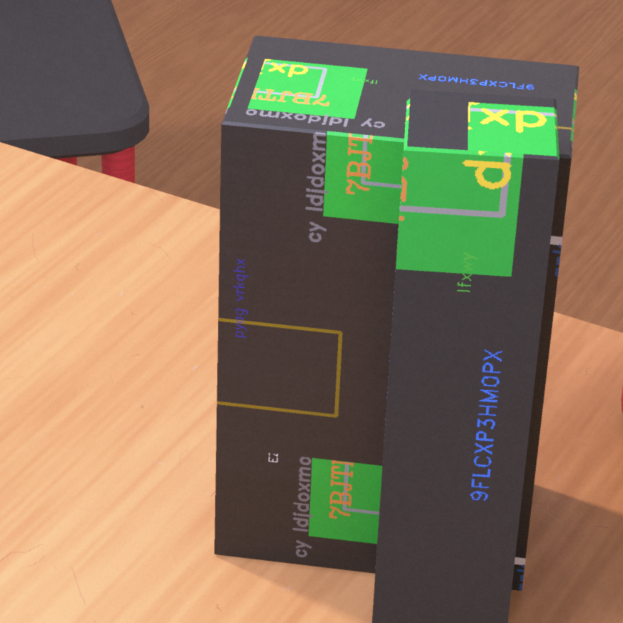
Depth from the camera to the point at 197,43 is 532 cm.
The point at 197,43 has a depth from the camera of 532 cm.
